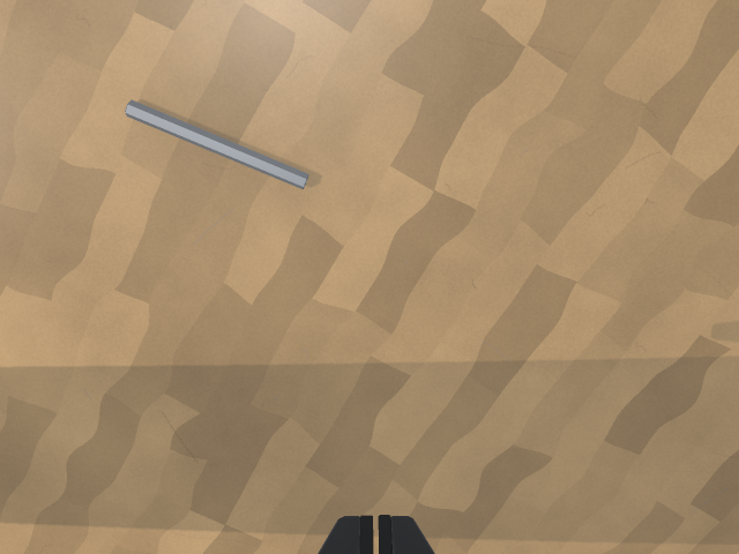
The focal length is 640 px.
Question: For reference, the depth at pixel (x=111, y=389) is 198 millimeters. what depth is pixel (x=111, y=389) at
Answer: 198 millimeters.

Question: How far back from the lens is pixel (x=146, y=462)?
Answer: About 206 millimeters.

